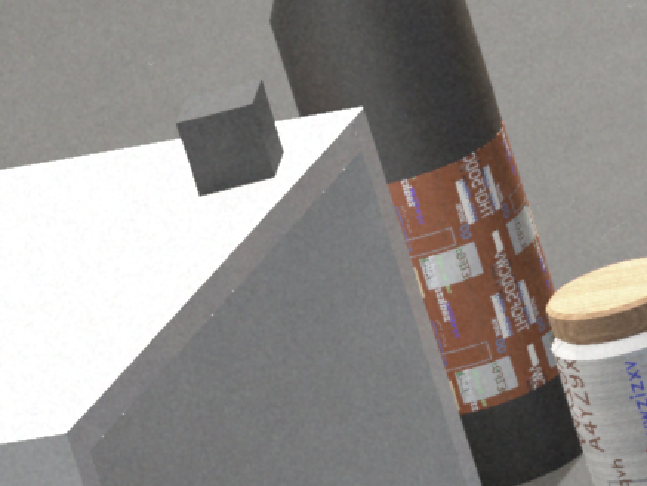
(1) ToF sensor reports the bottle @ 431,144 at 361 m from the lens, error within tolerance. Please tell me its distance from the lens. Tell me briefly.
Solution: Roughly 361 cm. The 361 m figure must have the wrong number or unit.
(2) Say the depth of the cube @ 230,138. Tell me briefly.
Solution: 338 cm.
